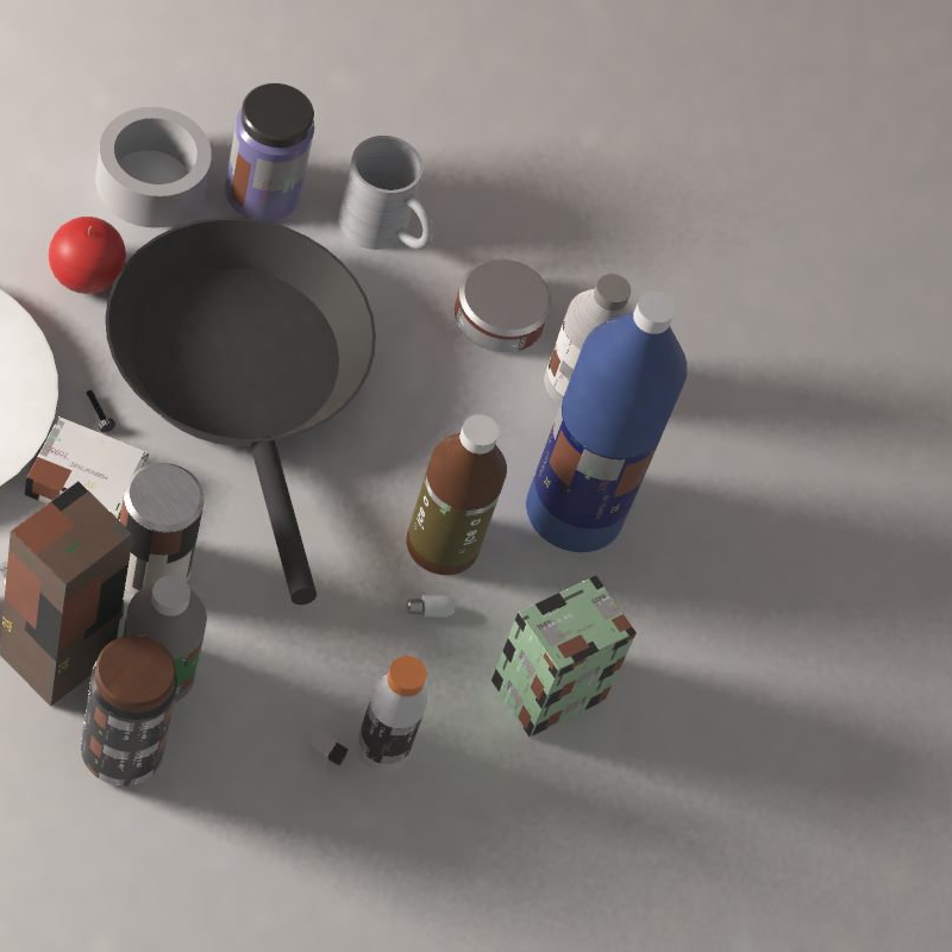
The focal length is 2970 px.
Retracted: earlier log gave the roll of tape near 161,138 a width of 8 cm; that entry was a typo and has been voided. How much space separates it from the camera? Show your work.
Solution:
Real span: about 10.1 cm
Edge pixels: (97, 158), (208, 176)
Apparent span = sqrt((208 - 97)^2 + (176 - 158)^2) = 112 px
Distance from the camera = focal length * real span / apparent span = 2970 * 10.1 / 112 = 267.8 cm
